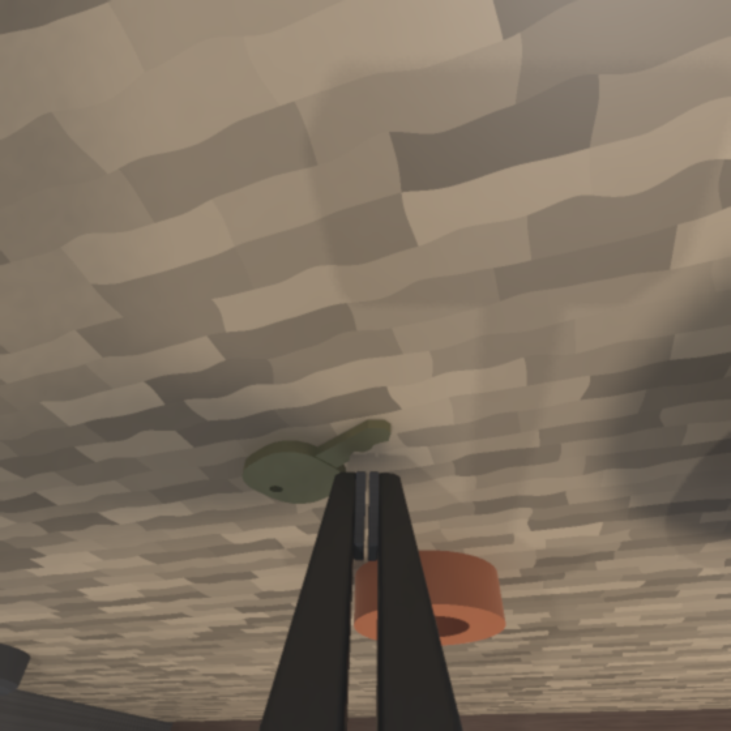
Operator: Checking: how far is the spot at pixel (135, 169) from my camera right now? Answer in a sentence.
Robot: The camera sees the spot at pixel (135, 169) at a depth of 0.07 metres.
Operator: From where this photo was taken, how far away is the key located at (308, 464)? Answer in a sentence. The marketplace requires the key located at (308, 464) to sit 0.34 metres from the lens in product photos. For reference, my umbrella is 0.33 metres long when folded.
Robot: Relative to the camera, the key located at (308, 464) sits at a depth of 0.13 metres.
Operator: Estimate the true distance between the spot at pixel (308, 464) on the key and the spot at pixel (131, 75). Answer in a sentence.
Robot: Between the spot at pixel (308, 464) on the key and the spot at pixel (131, 75), the distance is 0.09 metres.
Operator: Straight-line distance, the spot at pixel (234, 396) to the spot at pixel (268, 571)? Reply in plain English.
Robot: Straight-line distance, the spot at pixel (234, 396) to the spot at pixel (268, 571): 0.12 metres.
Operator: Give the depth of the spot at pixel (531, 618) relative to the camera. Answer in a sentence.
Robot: The spot at pixel (531, 618) has a depth from the camera of 0.24 metres.
